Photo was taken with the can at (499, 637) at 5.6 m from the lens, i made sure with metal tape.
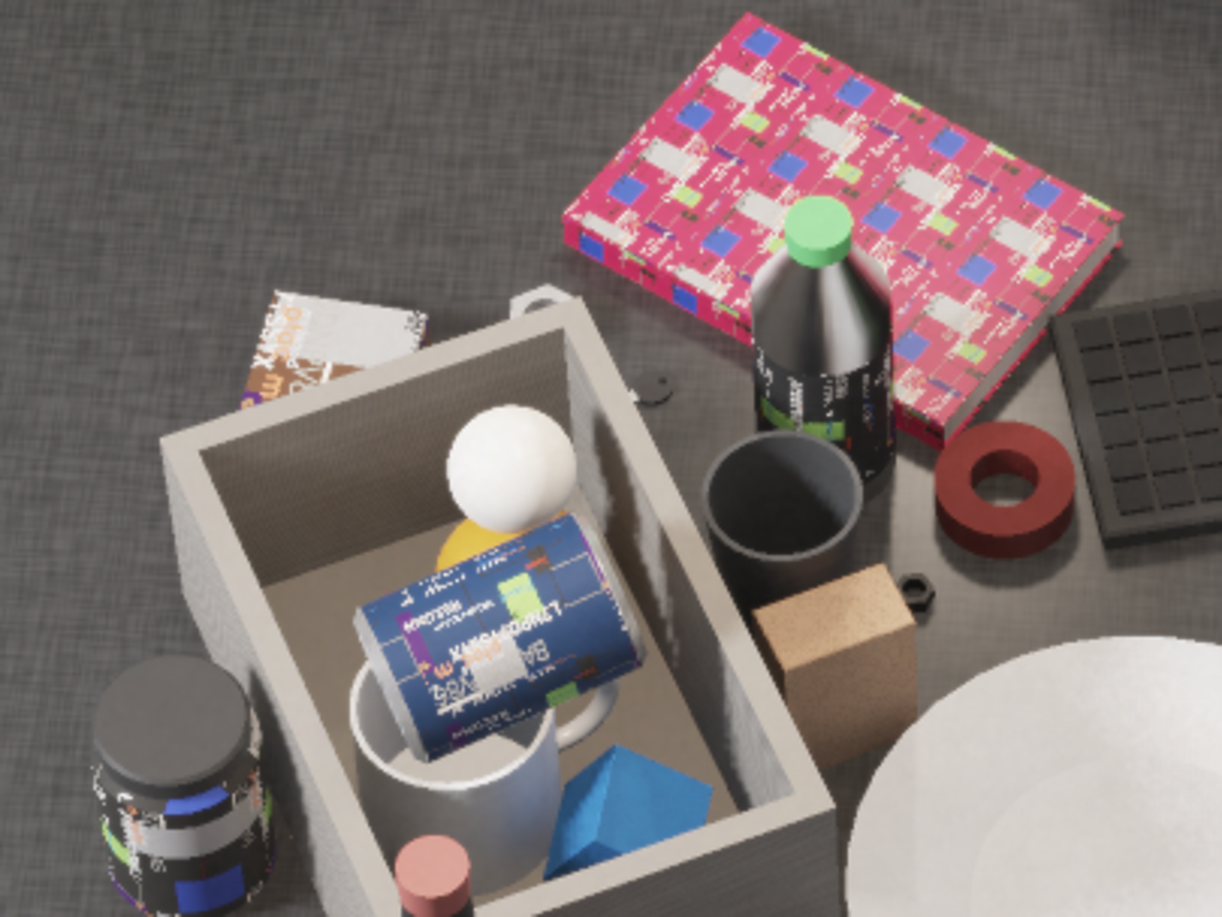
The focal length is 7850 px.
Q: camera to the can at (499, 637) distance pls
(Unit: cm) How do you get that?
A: Depth = 560.0 cm (given)
There's nothing to calculate: the depth is 560.0 cm.
